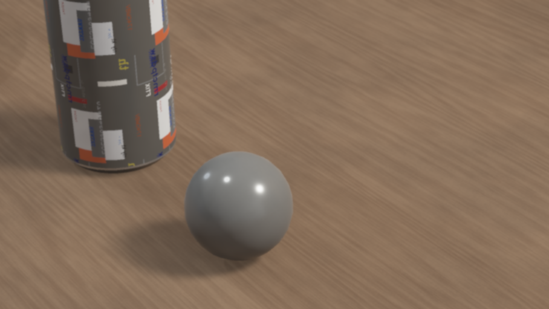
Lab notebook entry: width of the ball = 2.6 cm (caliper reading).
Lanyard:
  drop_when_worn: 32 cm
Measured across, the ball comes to 2.6 cm.
